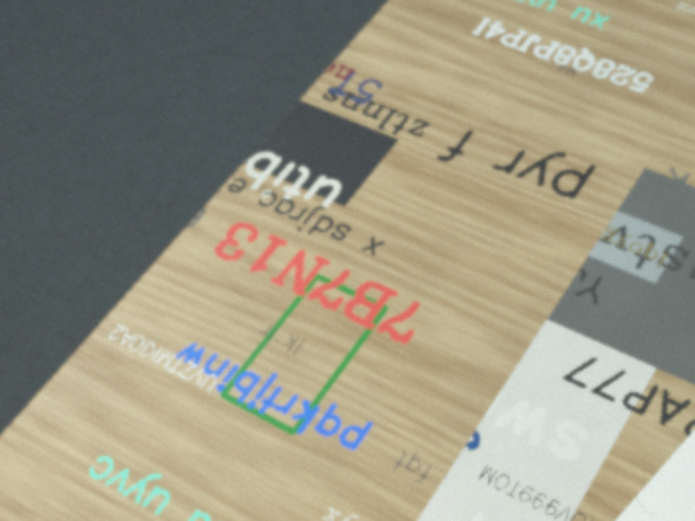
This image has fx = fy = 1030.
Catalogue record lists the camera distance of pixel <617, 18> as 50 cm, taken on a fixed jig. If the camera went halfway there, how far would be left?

25 cm.

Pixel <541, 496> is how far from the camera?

Roughly 36.6 cm.

